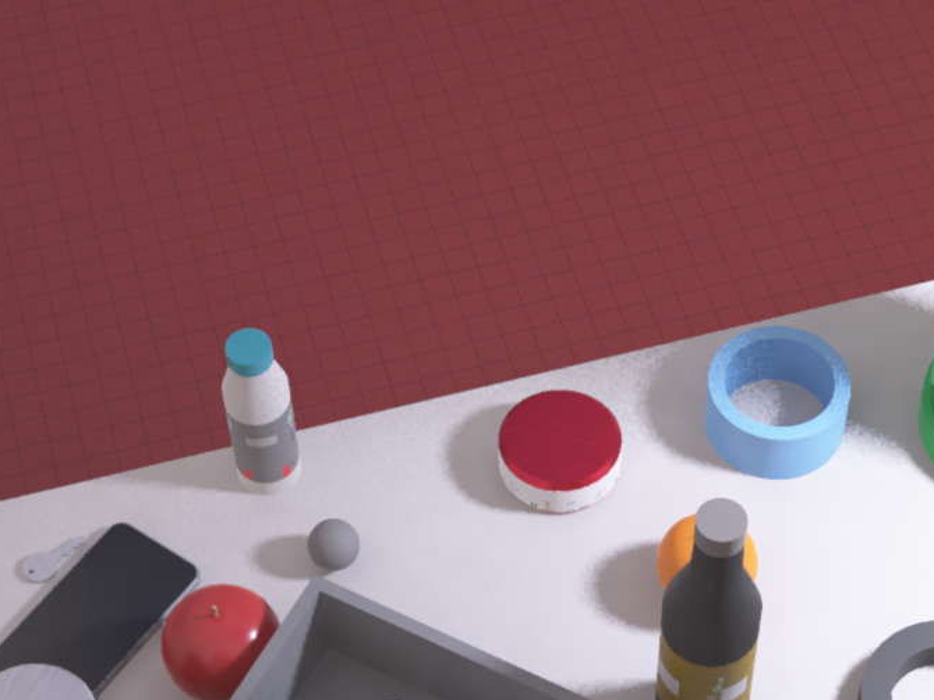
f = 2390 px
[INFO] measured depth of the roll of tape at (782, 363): 168 centimeters
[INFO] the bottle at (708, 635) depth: 141 centimeters
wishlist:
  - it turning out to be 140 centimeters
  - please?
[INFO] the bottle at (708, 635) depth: 141 centimeters
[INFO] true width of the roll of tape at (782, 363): 10 centimeters
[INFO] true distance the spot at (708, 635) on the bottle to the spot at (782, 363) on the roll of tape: 33 centimeters
